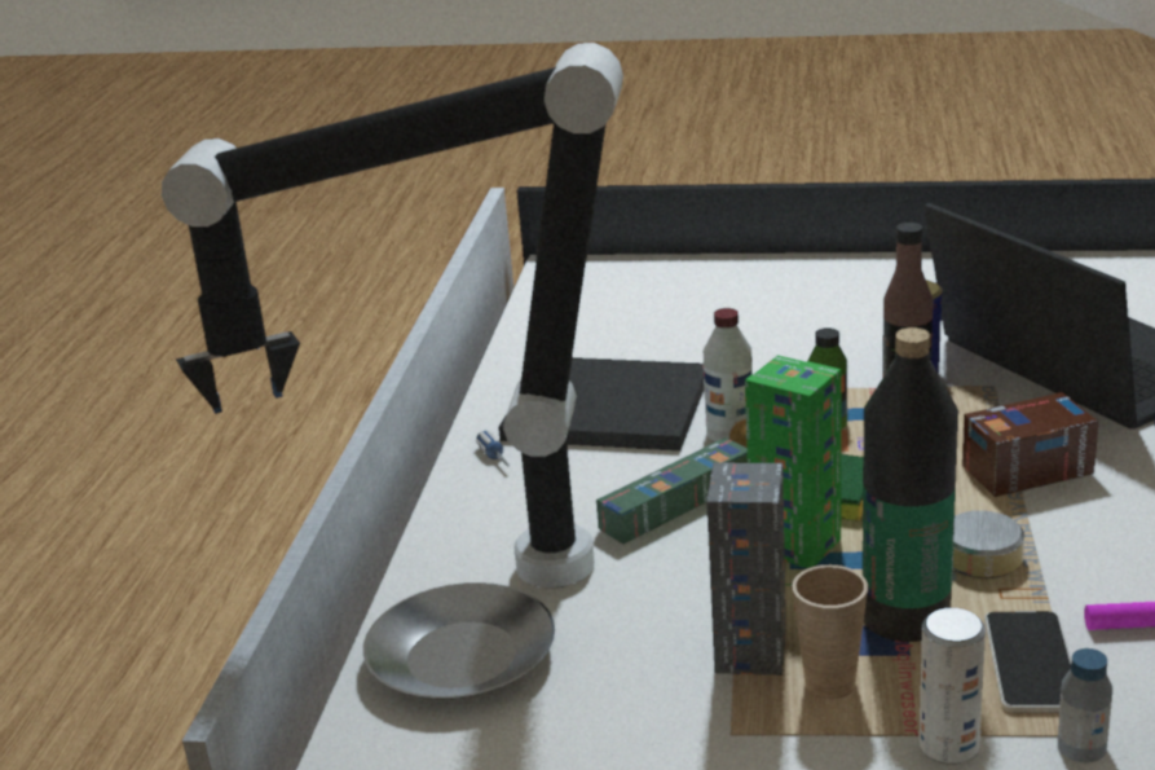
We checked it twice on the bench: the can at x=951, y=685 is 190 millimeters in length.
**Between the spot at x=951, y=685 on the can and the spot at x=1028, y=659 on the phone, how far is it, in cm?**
26

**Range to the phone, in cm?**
208

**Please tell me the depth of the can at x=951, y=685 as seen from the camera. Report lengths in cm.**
187

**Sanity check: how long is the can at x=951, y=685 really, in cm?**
19

